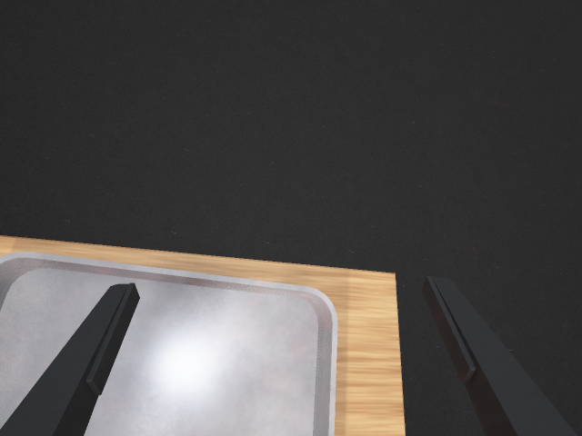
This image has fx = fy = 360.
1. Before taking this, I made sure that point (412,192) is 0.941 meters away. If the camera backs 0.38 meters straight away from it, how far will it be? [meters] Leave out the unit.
1.321
